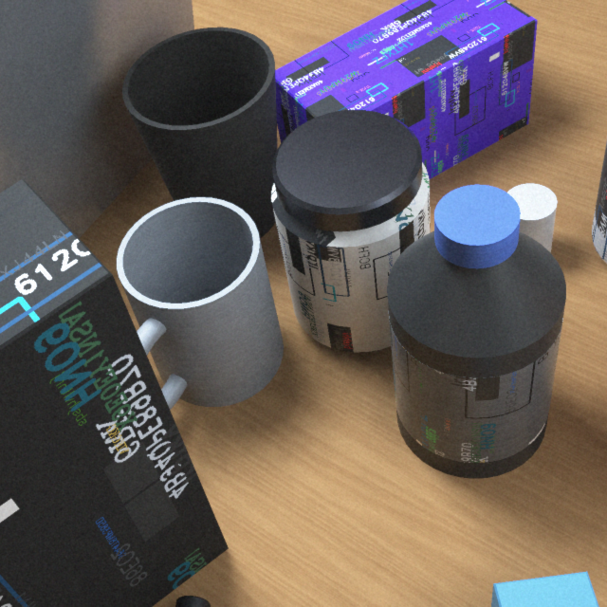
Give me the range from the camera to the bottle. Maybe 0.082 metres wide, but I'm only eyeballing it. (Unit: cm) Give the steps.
Physical size ≈ 6.4 cm
Opposite edges: (390, 331), (561, 331)
Apparent size = 561 − 390 = 171 px
Focal length ≈ 960 px
Depth = focal length × physical size / apparent size = 960 × 6.4 / 171 = 35.9 cm
